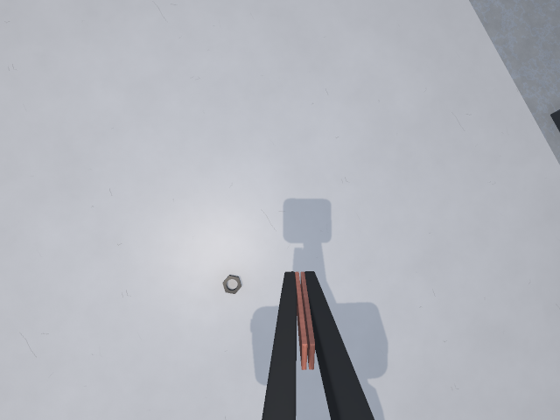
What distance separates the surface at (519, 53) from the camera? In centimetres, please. 128.2 centimetres
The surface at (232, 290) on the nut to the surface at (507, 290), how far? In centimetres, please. 29.9 centimetres
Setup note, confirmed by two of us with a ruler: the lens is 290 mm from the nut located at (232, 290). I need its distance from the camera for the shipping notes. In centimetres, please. 29 centimetres
